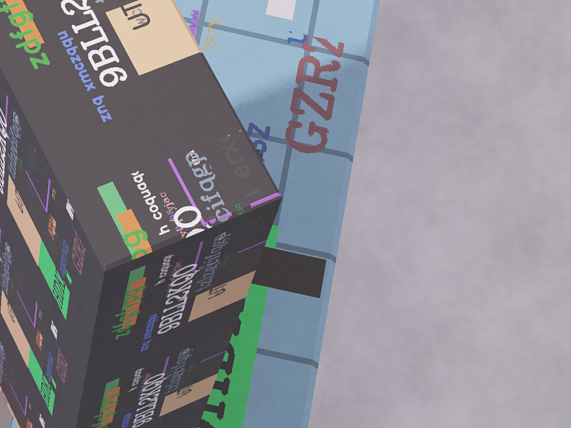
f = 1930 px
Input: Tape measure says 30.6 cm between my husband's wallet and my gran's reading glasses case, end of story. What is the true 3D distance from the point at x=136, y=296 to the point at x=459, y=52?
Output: 95.7 cm
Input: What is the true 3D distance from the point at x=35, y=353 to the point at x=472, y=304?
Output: 80.9 cm
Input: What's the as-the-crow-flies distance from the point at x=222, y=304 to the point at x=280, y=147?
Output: 15.7 cm
